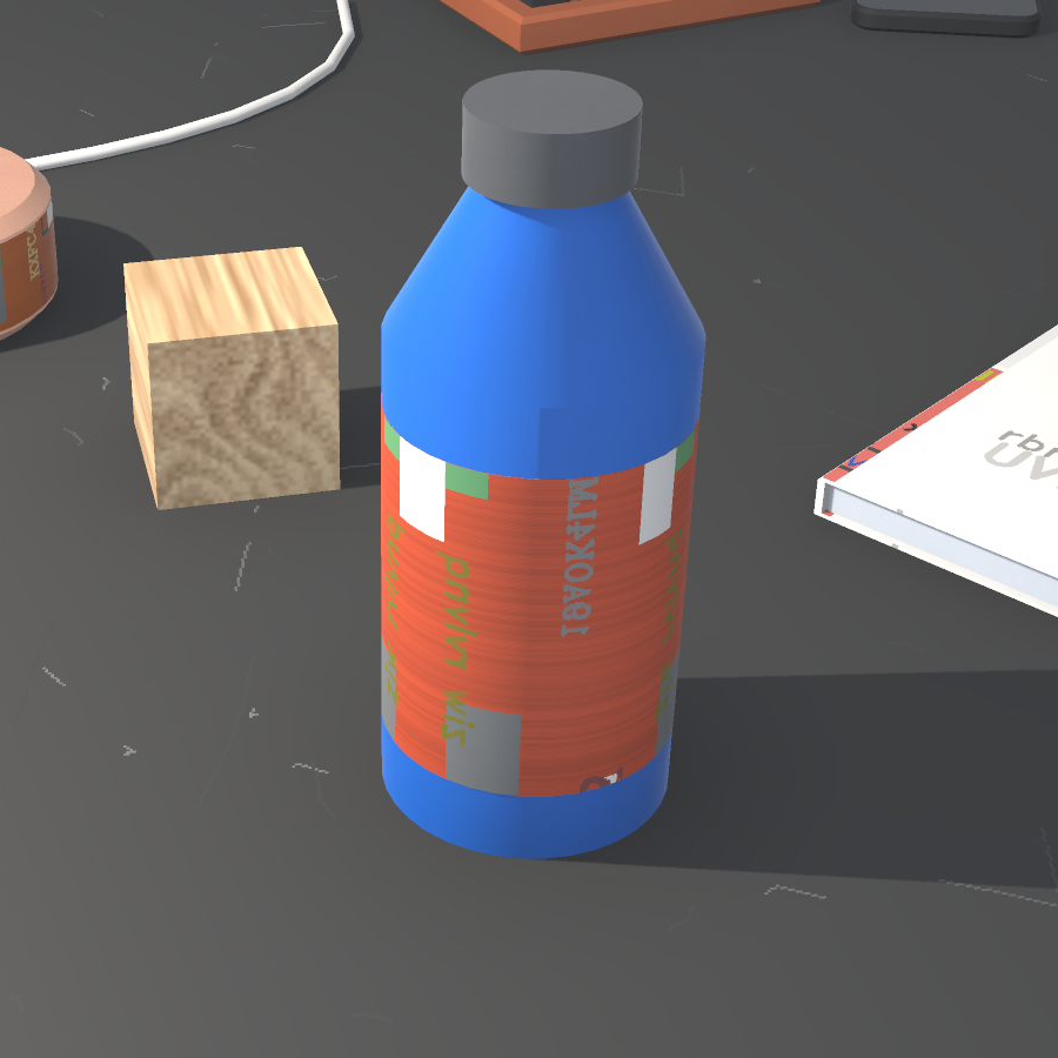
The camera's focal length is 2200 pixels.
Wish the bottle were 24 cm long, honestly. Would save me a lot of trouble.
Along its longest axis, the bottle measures 14.6 cm.
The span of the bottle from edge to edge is 5.6 cm.
